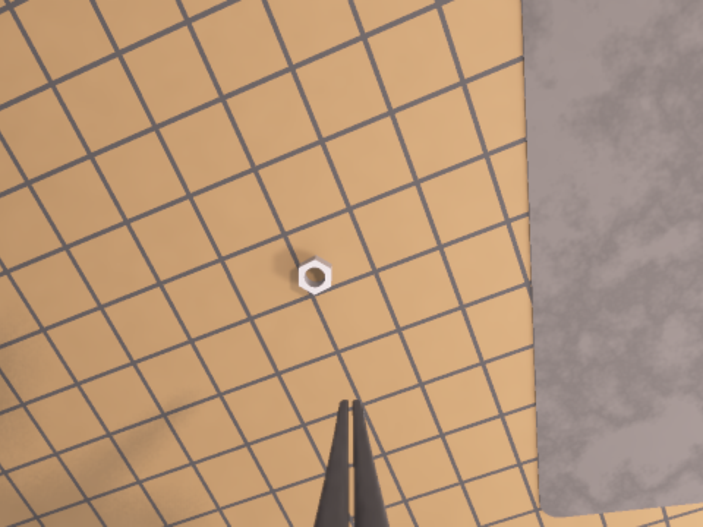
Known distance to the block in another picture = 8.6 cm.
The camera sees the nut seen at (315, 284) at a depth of 21.5 cm.
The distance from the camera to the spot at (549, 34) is 18.9 cm.
